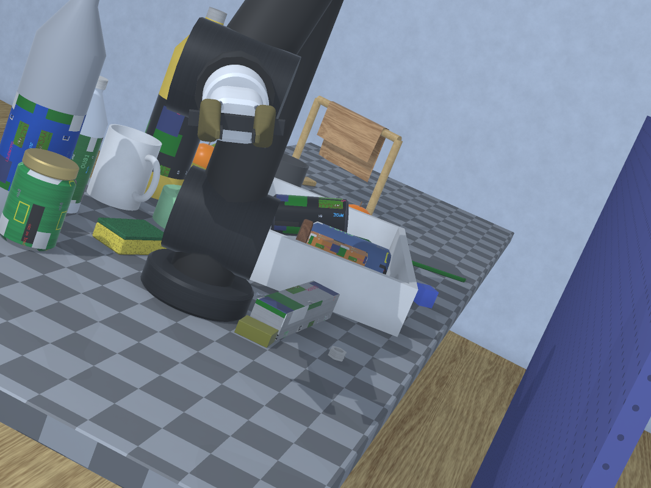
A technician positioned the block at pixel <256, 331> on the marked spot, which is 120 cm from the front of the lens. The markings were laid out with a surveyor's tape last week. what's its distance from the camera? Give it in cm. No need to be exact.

120

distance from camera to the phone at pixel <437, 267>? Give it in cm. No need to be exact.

190

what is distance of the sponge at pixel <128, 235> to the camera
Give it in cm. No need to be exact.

130

